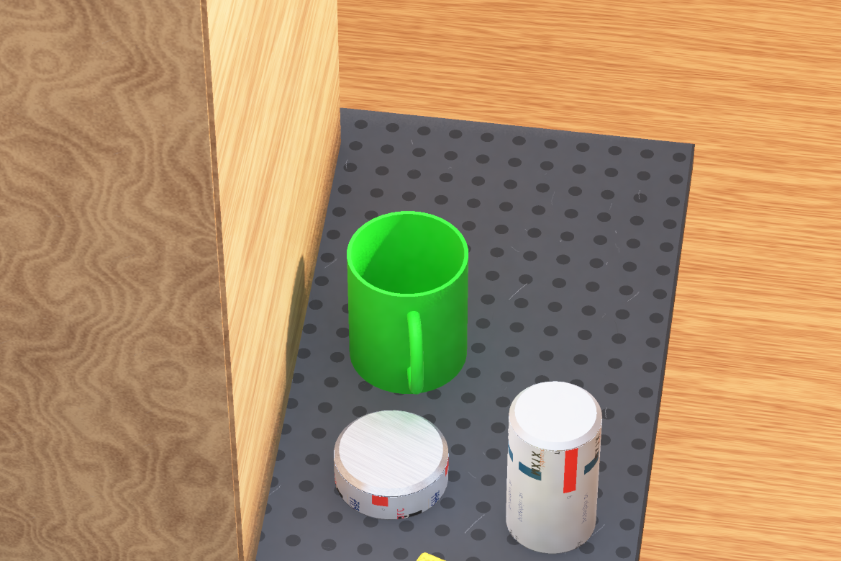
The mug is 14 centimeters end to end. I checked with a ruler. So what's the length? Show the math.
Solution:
Real span: about 14.0 cm (given)
No estimate is needed, so the answer is 14.0 cm.
